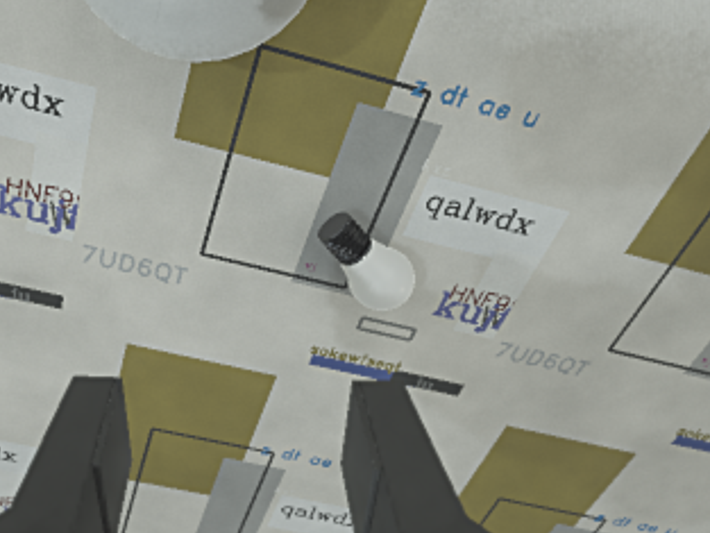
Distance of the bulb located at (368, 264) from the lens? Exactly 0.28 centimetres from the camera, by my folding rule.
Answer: About 20 centimetres, going by the photo. Is 0.28 centimetres a typo?
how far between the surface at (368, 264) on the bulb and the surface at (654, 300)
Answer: approx 12.4 centimetres
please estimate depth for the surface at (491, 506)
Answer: Roughly 30.9 centimetres from the viewpoint.
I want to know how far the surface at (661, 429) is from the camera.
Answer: 29.8 centimetres from the camera.
